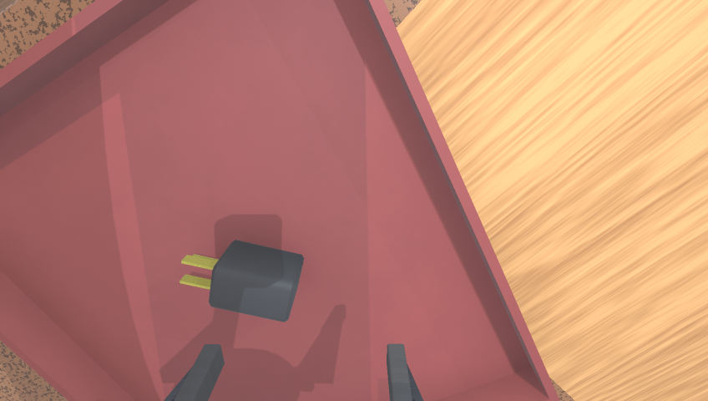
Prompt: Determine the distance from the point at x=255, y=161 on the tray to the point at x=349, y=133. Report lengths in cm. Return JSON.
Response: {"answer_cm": 5.3}

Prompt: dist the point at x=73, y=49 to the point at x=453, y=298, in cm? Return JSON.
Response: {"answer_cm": 23.4}

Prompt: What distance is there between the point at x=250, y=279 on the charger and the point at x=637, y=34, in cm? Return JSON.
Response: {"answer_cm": 21.9}

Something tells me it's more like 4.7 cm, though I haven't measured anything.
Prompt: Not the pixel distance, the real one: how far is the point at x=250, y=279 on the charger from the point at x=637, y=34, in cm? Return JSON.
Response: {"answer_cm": 21.9}

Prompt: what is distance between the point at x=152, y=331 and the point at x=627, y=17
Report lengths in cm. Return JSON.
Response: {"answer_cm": 31.8}

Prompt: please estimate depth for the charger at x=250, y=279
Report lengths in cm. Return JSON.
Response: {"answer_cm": 17.4}

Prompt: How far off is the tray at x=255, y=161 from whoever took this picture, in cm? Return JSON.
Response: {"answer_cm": 18.5}

